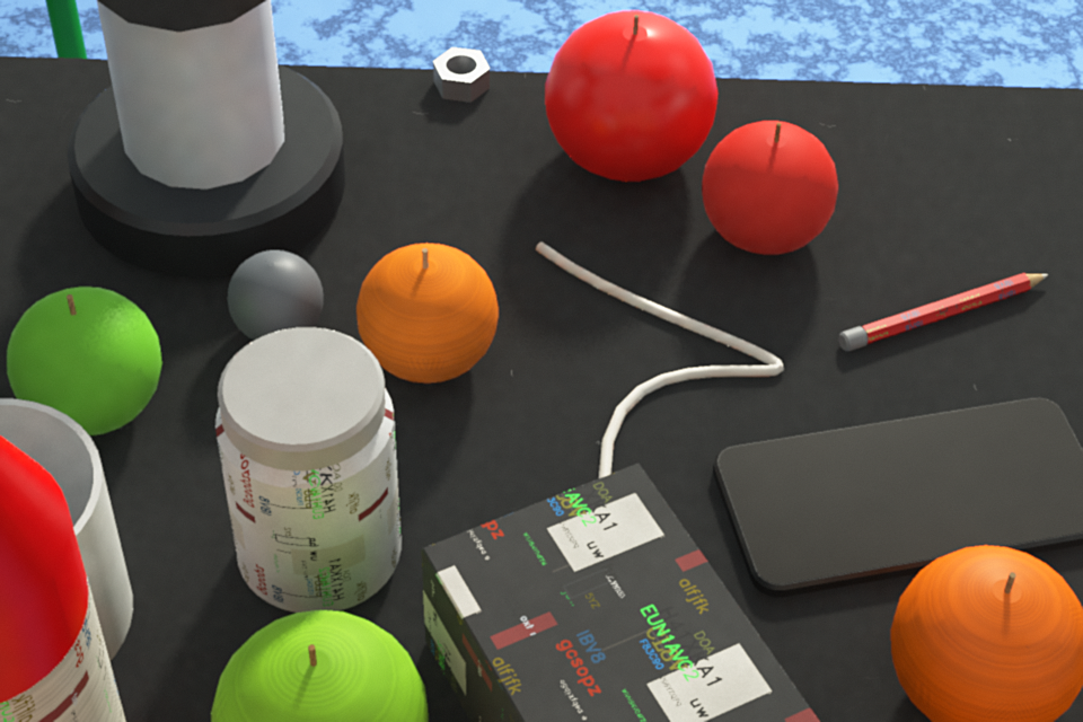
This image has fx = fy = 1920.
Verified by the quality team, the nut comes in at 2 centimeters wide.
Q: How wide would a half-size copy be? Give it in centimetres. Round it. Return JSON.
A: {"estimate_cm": 1}
